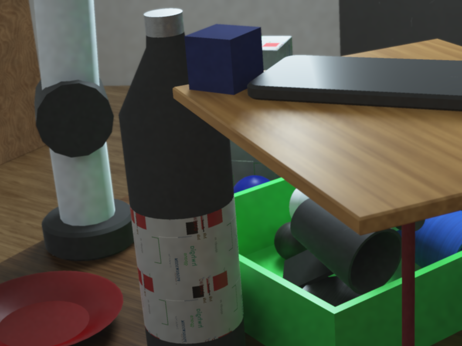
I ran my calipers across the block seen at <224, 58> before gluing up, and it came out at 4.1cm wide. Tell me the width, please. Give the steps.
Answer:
Actual size ≈ 4.1 cm, as given
So the width is 4.1 cm.
